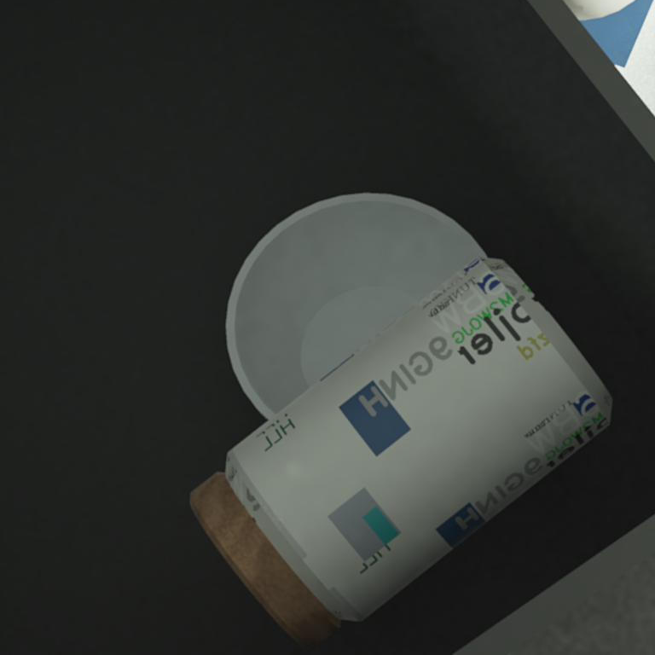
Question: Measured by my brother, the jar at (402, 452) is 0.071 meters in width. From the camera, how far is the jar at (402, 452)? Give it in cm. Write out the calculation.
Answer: Physical span = 7.1 cm (from the question)
Endpoints: (334, 369), (467, 537)
Span in the image = √((467 - 334)² + (537 - 369)²) = 214 px
Focal length ≈ 2660 px
Distance from the camera = focal length × physical span / span in the image = 2660 × 7.1 / 214 = 88.3 cm
